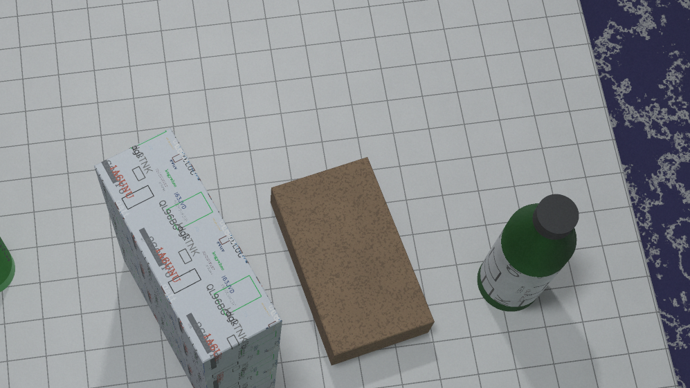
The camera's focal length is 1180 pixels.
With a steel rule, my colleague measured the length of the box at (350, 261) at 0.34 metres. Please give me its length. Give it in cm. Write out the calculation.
True size = 34.0 cm (your figure)
So the length is 34.0 cm.
